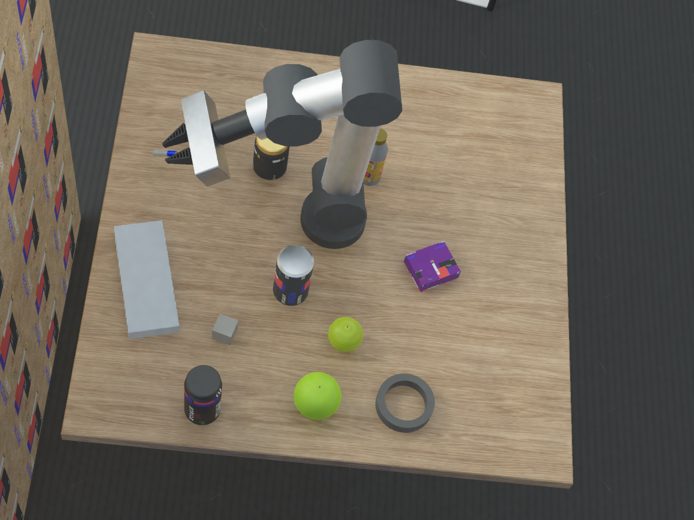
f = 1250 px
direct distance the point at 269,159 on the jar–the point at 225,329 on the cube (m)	0.35
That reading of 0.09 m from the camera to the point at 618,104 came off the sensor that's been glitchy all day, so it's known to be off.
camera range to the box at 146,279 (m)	2.26
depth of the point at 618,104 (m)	3.64
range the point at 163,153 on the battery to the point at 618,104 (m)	1.88
